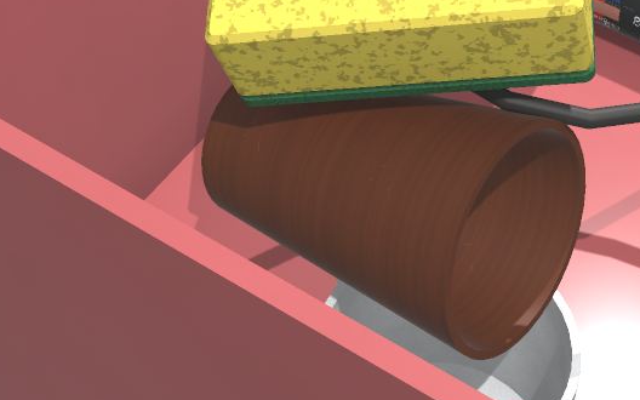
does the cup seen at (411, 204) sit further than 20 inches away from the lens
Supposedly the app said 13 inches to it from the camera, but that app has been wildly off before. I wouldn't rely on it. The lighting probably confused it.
nope
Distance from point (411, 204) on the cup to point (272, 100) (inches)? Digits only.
2
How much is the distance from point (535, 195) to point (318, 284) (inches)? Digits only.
5
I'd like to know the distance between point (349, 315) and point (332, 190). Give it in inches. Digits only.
3
